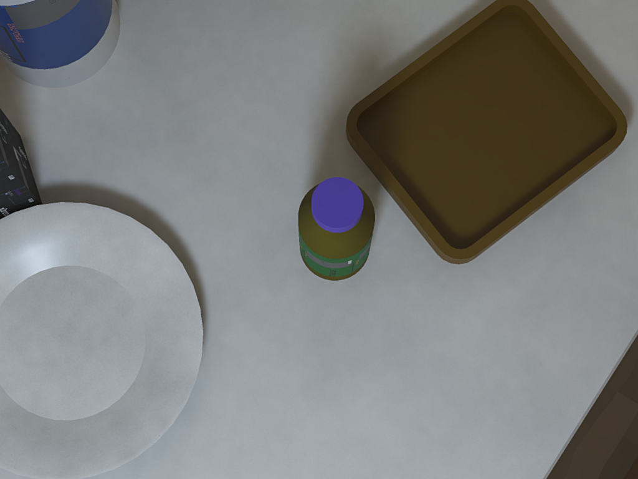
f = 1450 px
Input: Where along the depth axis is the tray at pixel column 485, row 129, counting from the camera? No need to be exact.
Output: 0.97 m
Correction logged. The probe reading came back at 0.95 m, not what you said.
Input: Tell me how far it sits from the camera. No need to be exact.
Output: 0.95 m
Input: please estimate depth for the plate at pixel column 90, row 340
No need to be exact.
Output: 0.92 m
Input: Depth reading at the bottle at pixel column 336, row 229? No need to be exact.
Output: 0.81 m
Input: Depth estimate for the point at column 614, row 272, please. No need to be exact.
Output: 0.93 m
